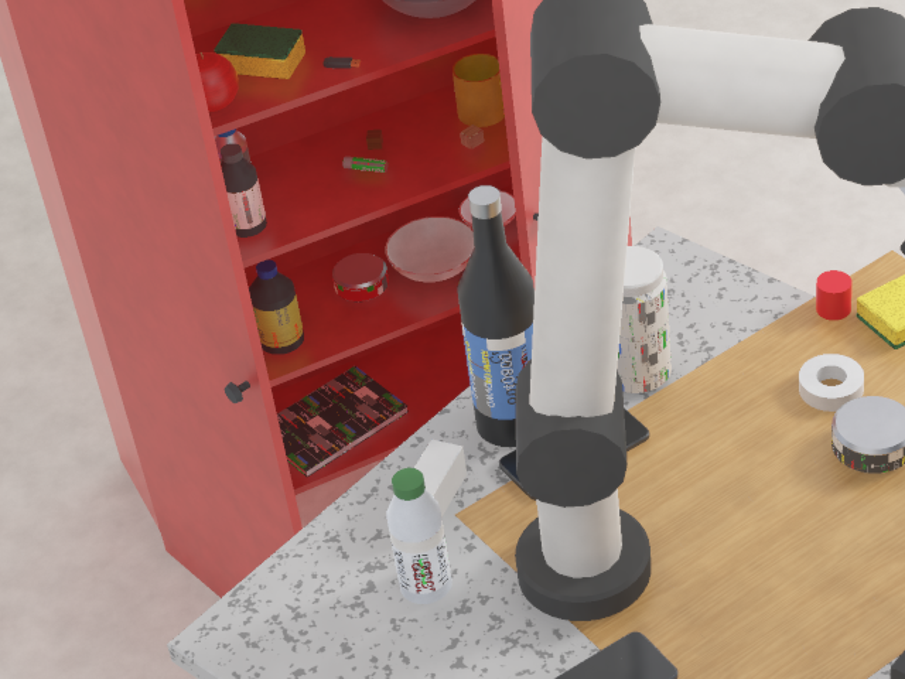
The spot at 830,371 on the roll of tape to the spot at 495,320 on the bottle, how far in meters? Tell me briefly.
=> About 0.38 m.
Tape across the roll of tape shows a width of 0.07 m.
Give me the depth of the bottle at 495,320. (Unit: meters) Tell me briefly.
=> The depth is 2.21 m.
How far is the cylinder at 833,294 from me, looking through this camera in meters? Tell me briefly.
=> It's 2.43 m away.
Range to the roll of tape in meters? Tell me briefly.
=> 2.38 m.
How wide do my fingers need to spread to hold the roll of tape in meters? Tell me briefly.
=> From what you told me, 0.07 m.
